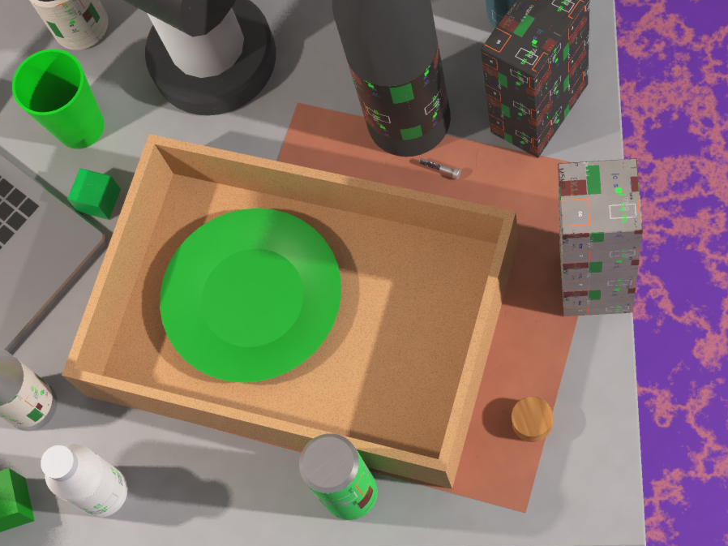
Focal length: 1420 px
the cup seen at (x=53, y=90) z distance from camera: 1.51 metres
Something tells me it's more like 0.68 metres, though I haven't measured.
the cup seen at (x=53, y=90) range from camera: 1.51 metres
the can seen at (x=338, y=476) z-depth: 1.22 metres
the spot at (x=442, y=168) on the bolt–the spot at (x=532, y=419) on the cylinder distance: 0.28 metres
